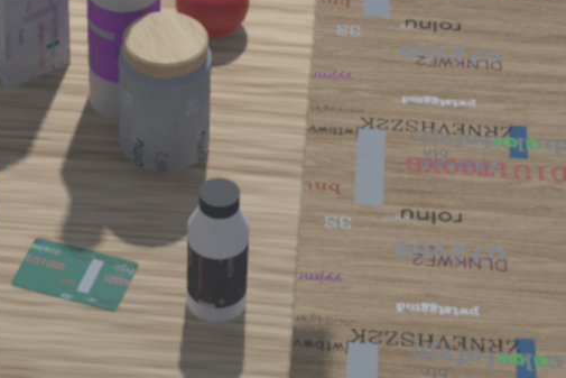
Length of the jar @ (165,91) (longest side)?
about 0.13 m
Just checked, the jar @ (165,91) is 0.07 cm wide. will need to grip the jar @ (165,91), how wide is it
It looks closer to 0.07 m, so I'd double-check that 0.07 cm.
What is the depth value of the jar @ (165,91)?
about 1.69 m
